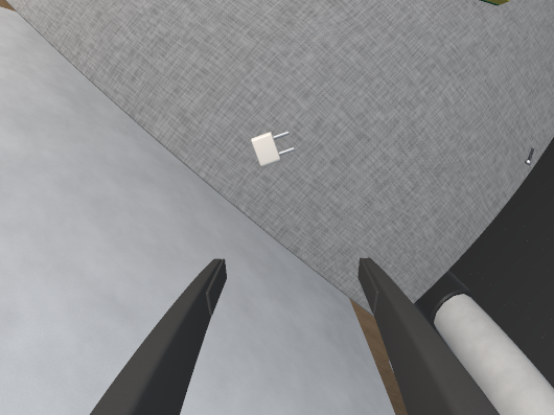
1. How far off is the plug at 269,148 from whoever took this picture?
12 inches
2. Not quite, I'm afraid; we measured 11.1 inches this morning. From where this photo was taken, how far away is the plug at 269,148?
11.1 inches
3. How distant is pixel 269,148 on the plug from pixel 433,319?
12.6 inches
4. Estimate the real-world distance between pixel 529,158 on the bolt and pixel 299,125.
13 inches
